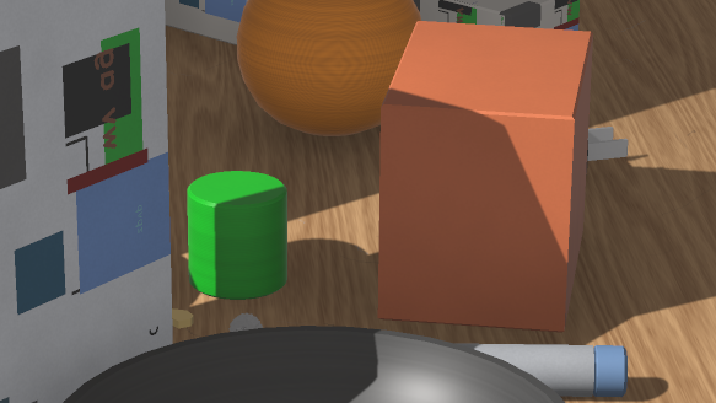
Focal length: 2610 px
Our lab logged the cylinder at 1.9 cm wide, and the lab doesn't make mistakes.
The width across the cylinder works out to 1.9 cm.
